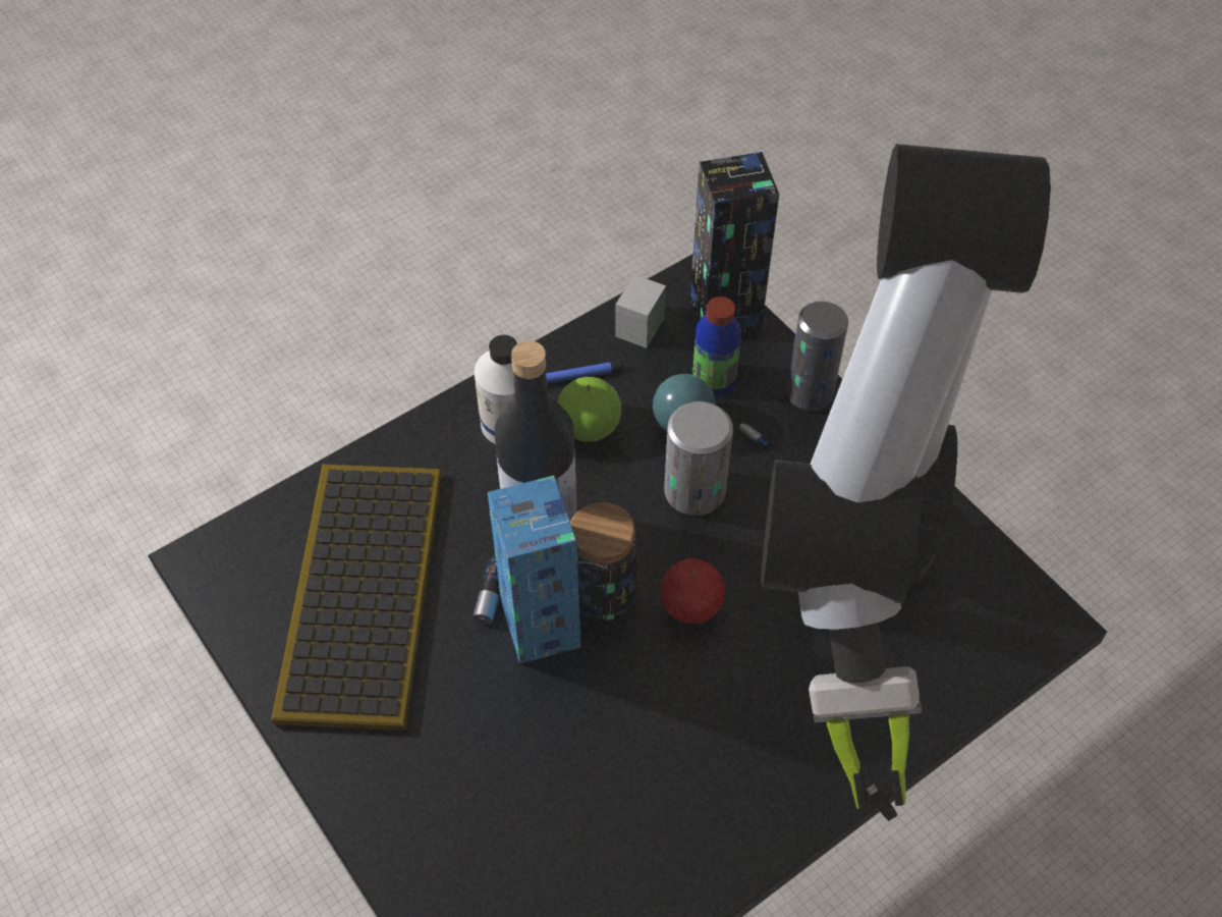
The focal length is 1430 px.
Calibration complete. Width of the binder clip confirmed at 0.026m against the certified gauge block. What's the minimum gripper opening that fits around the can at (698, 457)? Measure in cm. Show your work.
Distance from the camera ≈ 146.0 cm
Edge pixels: (666, 455), (728, 462)
Span in pixels = √((728 - 666)² + (462 - 455)²) = 62 px
Actual span = distance from the camera × span in pixels / focal length = 146.0 × 62 / 1430 = 6.3 cm
